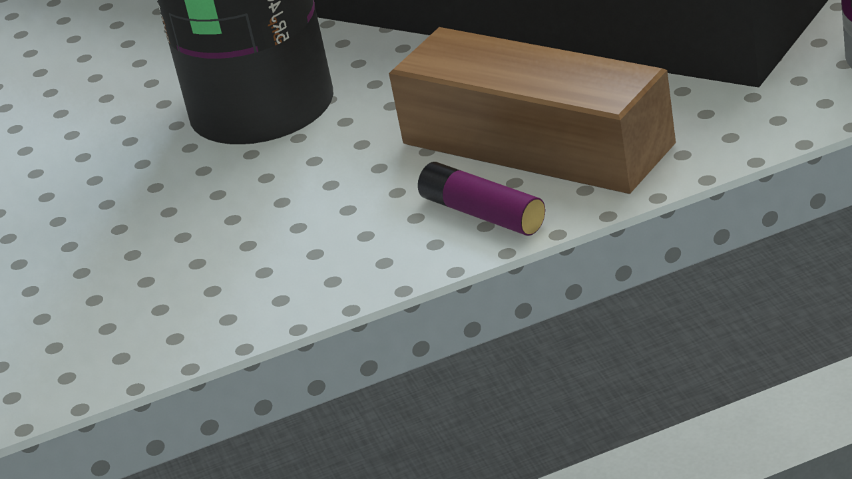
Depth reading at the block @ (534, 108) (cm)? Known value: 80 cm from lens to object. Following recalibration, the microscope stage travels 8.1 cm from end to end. The block @ (534, 108) has a depth from the camera of 80 cm.
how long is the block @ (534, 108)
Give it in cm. The span of the block @ (534, 108) along its longest direction is 10.9 cm.
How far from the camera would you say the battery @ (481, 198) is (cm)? The distance between the lens and the battery @ (481, 198) is 79.2 cm.
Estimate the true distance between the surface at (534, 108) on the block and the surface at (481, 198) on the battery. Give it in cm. Measured in 3D, the distance from the surface at (534, 108) on the block to the surface at (481, 198) on the battery is 3.9 cm.
